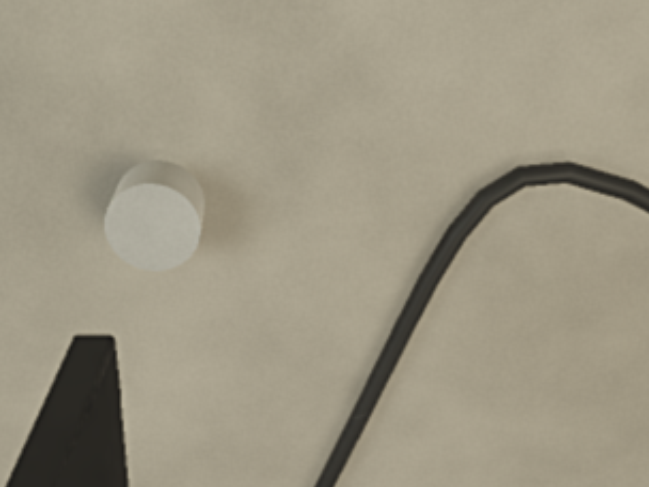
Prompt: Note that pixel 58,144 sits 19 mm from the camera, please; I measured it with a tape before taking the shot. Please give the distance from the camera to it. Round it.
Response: 19 mm can't be right. It looks like about 19 centimeters.

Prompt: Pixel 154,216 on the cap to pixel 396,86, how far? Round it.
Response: 7 centimeters

